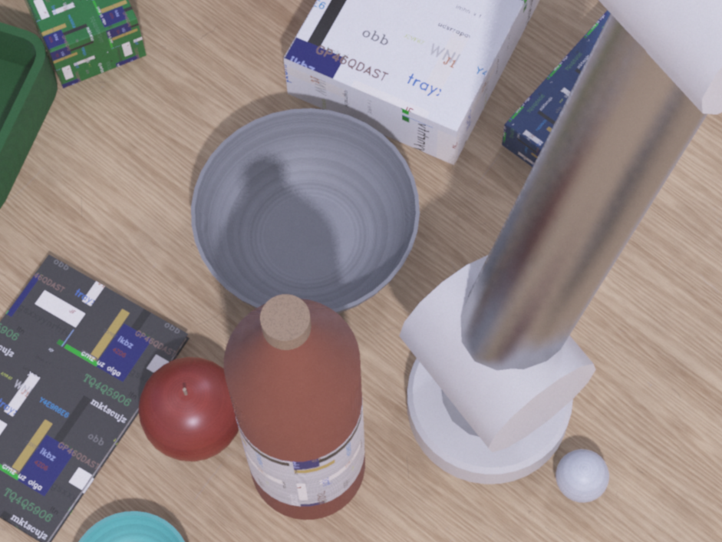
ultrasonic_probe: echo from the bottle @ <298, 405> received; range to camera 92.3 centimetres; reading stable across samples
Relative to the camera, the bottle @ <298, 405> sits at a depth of 92.3 centimetres.
